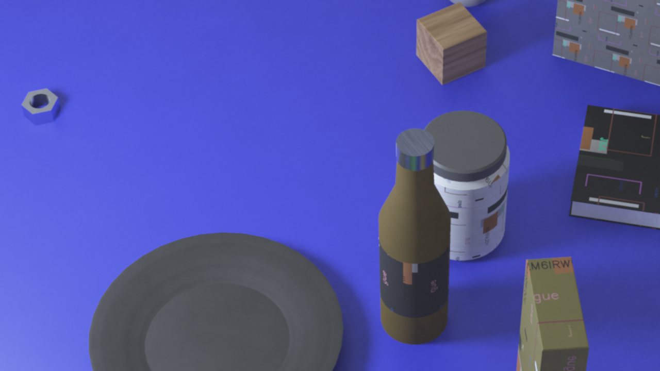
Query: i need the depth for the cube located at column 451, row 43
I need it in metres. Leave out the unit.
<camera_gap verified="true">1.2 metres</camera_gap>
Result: 1.2
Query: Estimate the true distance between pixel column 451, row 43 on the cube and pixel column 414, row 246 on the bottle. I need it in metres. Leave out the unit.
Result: 0.26
